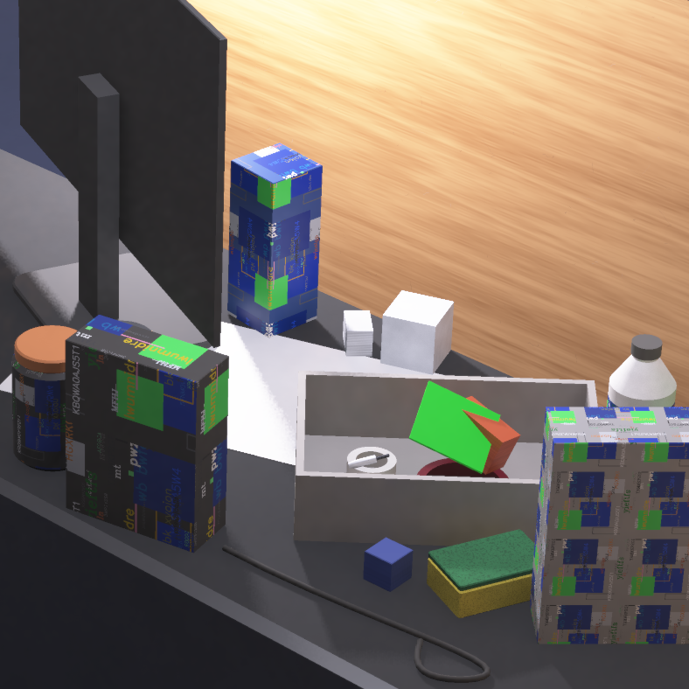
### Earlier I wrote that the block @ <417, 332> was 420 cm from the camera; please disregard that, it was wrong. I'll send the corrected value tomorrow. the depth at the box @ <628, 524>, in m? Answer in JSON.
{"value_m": 2.91}

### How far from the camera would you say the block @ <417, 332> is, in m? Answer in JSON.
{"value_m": 3.38}

